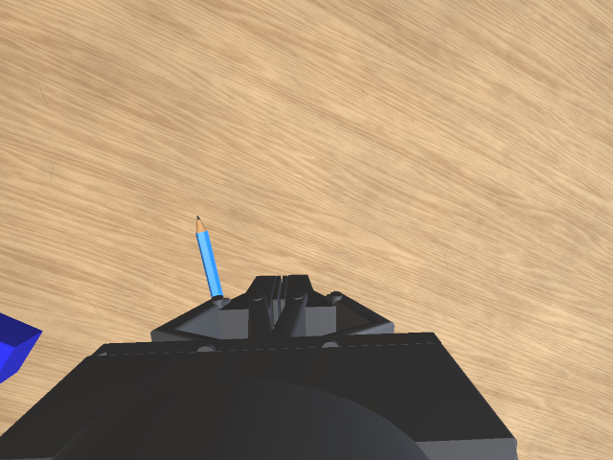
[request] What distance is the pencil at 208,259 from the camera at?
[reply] Roughly 19.1 cm.
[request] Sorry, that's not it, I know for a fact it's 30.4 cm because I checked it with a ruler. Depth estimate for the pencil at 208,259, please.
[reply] According to the information above, 30.4 cm.
